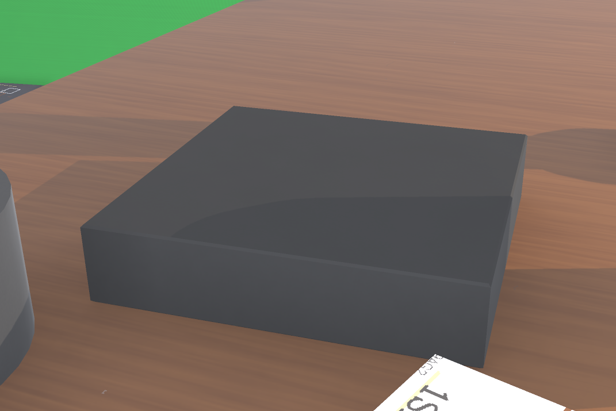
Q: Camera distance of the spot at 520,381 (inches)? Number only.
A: 9.6
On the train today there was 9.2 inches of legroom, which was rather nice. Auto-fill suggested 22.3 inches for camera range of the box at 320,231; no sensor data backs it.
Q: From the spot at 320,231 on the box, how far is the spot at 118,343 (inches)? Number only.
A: 2.9
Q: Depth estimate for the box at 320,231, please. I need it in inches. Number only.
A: 10.5
